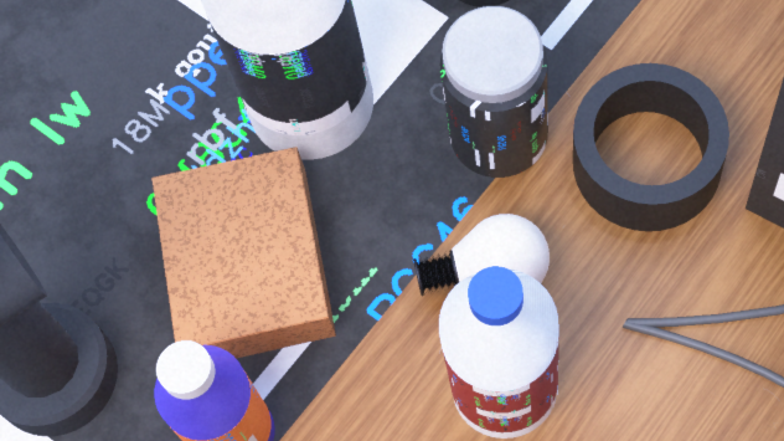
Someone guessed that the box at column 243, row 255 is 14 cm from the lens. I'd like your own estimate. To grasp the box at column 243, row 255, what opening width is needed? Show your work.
Distance ≈ 100.8 cm
Opposite edges: (165, 271), (318, 242)
Apparent size = √((318 − 165)² + (271 − 242)²) = 156 px
Focal length ≈ 1560 px
Real size = distance × apparent size ÷ focal length = 100.8 × 156 ÷ 1560 = 10.1 cm
